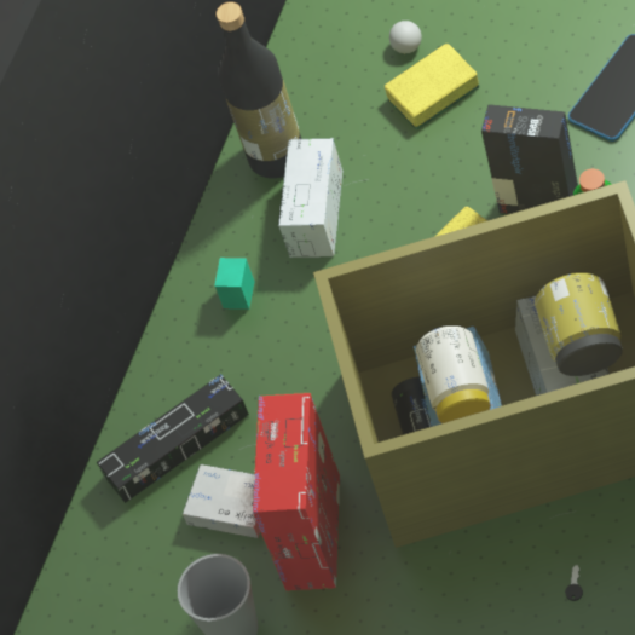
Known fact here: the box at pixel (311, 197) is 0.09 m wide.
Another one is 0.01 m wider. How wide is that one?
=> 0.1 m
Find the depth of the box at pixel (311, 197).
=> 4.25 m
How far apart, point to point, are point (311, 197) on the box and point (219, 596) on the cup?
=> 0.66 m
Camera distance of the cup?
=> 3.96 m
